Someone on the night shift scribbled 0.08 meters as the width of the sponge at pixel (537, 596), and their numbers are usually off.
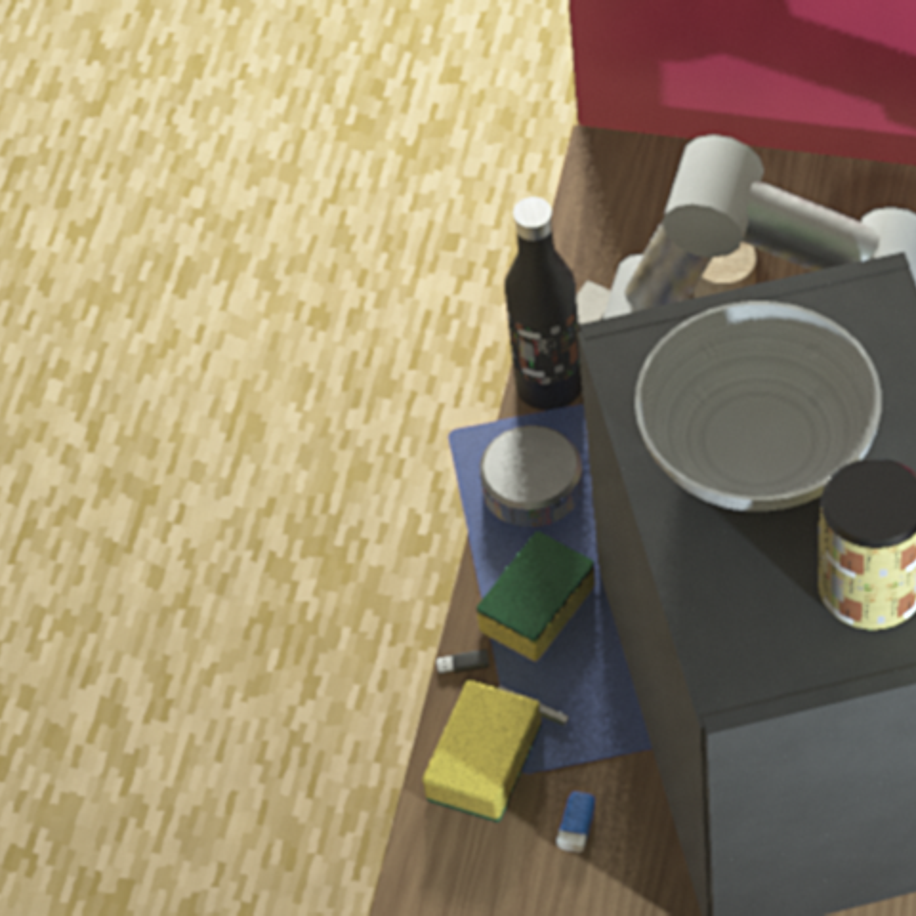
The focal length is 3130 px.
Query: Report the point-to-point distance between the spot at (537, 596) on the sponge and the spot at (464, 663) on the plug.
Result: 0.08 meters
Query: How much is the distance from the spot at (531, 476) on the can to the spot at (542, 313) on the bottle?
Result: 0.14 meters
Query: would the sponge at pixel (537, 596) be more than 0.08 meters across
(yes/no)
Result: no
